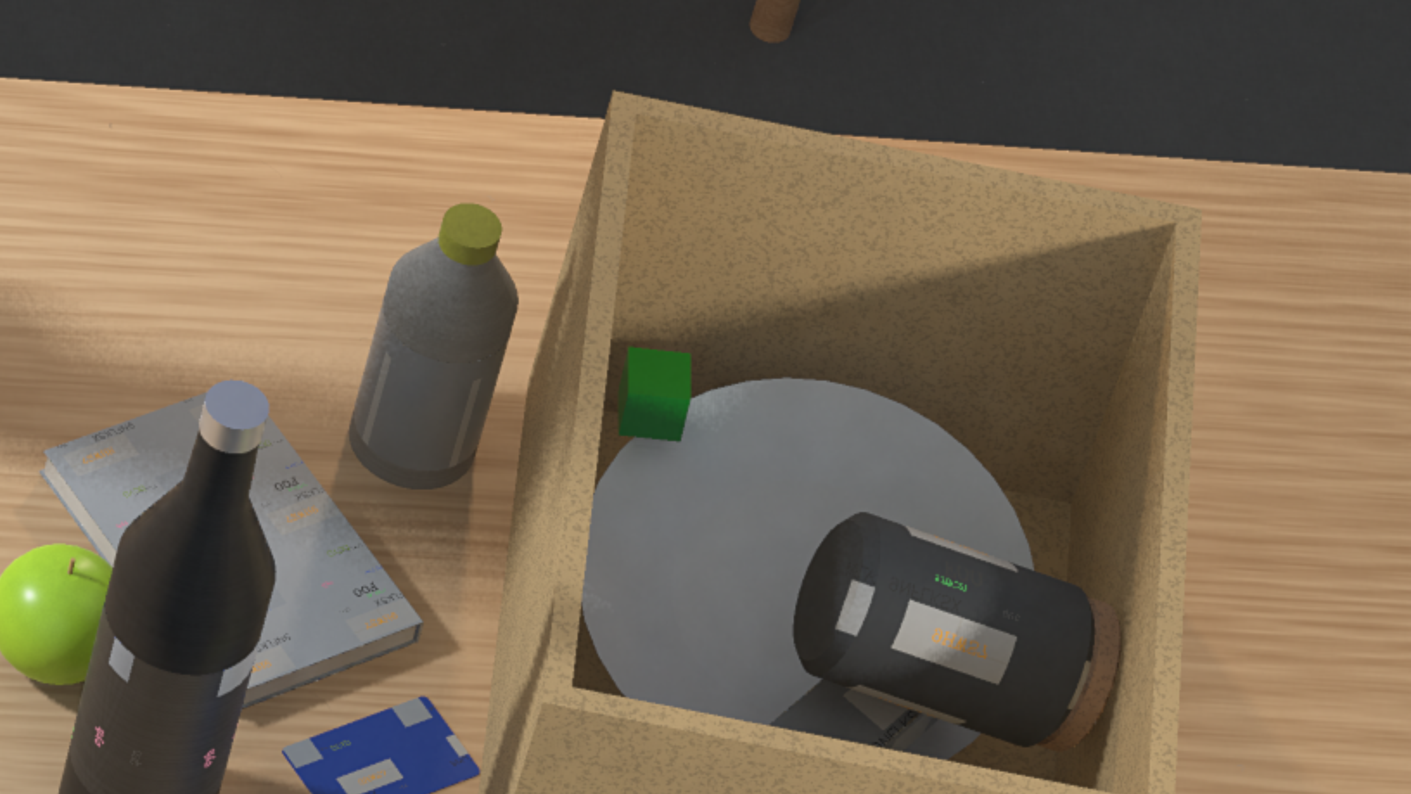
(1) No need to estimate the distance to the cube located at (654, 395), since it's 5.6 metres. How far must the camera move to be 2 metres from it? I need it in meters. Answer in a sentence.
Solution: Going by the figure you gave, it's 3.6 metres.
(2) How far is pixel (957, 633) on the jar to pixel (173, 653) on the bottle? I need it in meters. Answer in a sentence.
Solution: The direct distance between pixel (957, 633) on the jar and pixel (173, 653) on the bottle works out to 0.53 metres.
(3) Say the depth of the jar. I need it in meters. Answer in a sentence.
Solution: Along the camera's viewing axis, the jar is 5.41 metres out.
